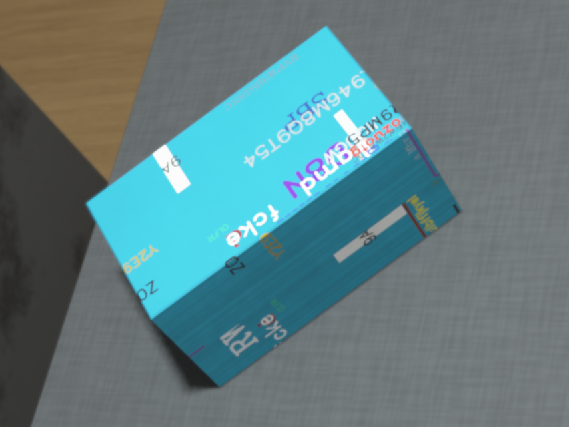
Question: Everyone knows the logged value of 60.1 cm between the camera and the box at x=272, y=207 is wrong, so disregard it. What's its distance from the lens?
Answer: 63.4 cm or so.

